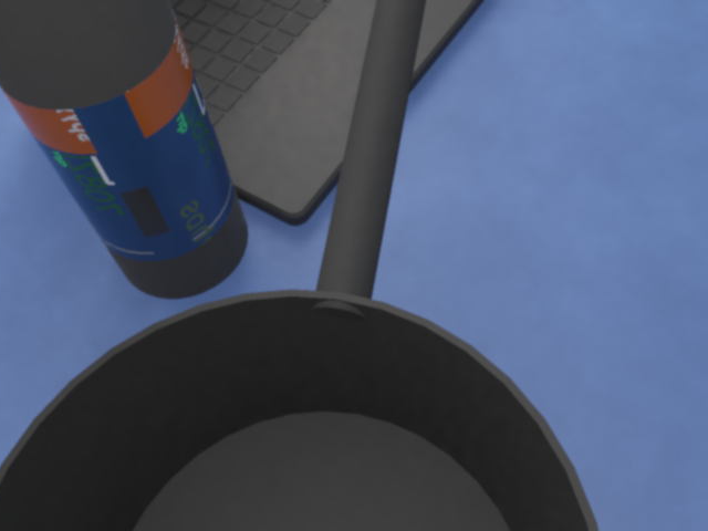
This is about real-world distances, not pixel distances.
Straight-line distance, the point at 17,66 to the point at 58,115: 25 millimetres.
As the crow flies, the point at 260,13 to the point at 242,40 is 27 millimetres.
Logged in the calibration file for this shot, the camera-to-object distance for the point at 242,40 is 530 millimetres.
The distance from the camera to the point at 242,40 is 530 millimetres.
